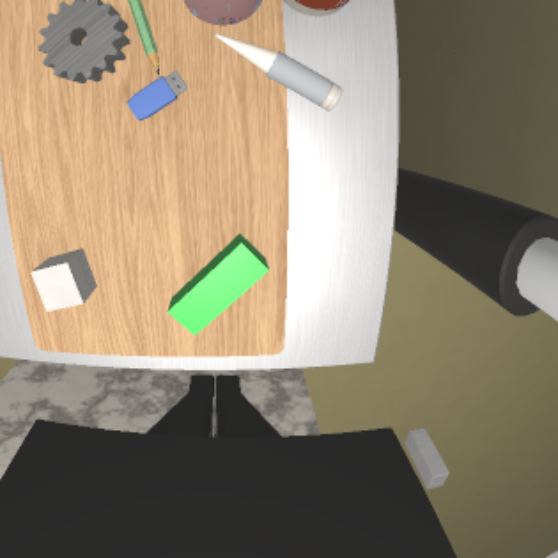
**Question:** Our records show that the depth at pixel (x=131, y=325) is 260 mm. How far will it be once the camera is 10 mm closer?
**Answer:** 250 mm

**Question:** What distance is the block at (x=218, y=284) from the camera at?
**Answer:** 233 mm

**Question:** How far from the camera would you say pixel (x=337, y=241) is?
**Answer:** 256 mm

